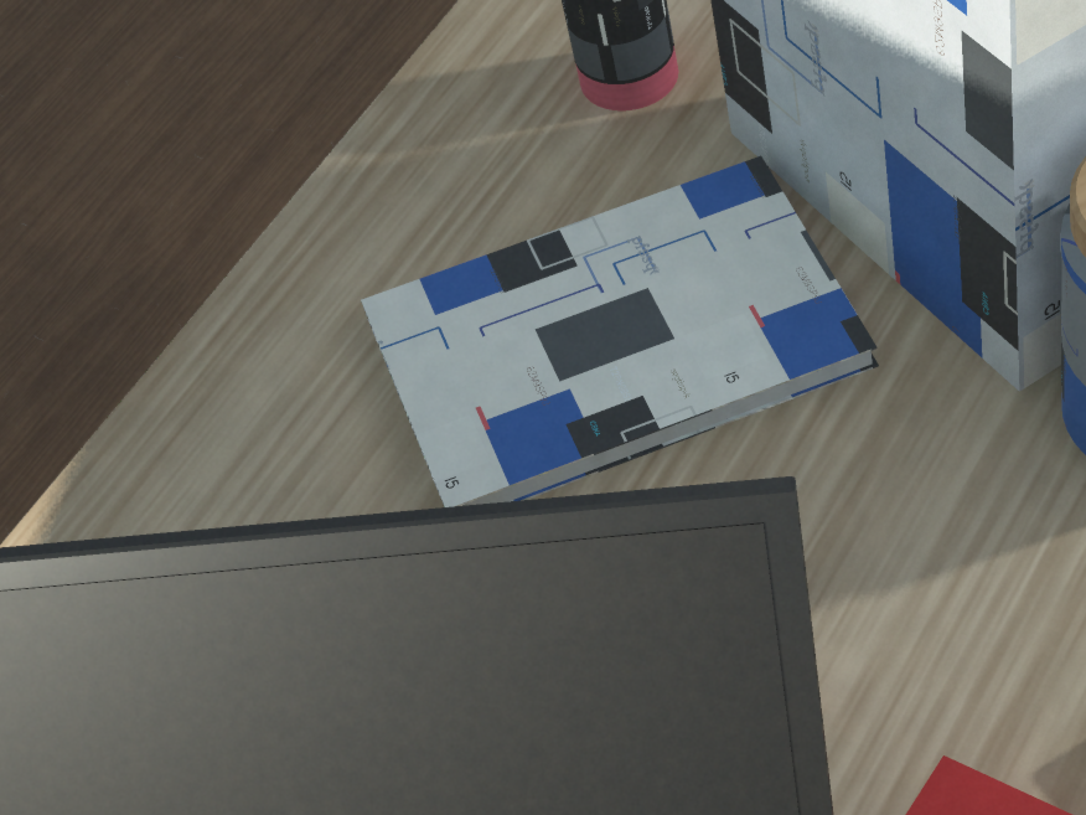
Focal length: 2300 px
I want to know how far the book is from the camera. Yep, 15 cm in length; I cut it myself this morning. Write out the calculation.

True size ≈ 15.0 cm (given)
Edges: (407, 413), (821, 256)
Apparent size = √((821 - 407)² + (413 - 256)²) = 443 px
Depth = focal length × true size / apparent size = 2300 × 15.0 / 443 = 77.9 cm
